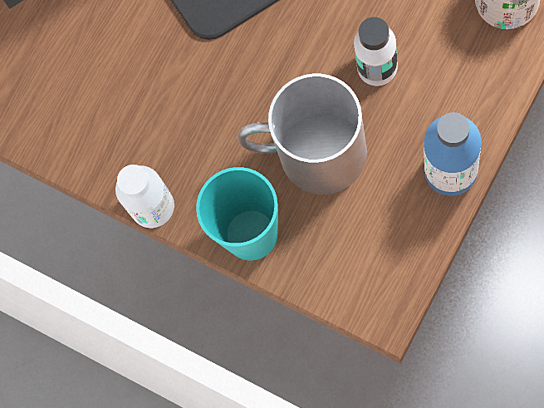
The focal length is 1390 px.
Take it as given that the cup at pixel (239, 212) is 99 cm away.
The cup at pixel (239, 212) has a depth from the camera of 99 cm.
